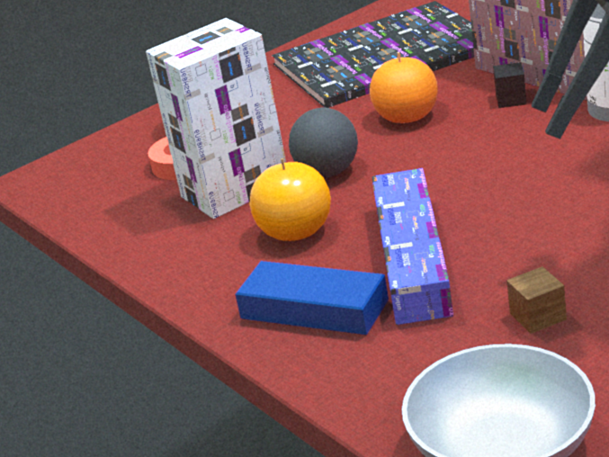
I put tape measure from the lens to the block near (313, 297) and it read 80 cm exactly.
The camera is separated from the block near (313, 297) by 80 cm.
